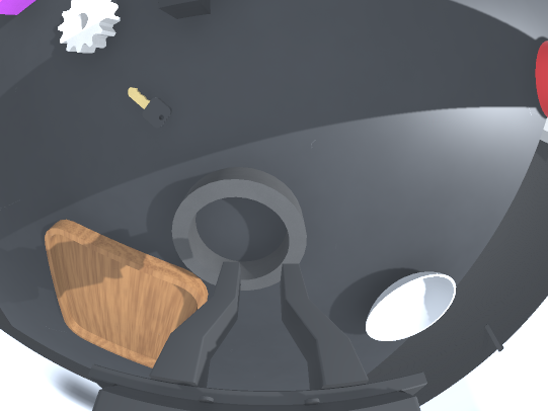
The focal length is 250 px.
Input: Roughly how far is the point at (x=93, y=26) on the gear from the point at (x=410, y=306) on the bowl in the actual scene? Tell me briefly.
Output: Estimated: 40.3 centimetres.
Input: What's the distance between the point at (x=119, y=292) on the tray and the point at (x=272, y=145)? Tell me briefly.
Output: Straight line: 23.6 centimetres.
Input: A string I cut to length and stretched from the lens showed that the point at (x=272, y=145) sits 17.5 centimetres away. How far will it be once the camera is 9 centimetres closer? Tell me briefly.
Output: Going by the figure you gave, it's 8.5 centimetres.
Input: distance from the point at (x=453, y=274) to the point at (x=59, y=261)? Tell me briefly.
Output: 47.4 centimetres
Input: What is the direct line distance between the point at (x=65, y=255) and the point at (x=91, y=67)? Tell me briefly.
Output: It comes to 20.9 centimetres.
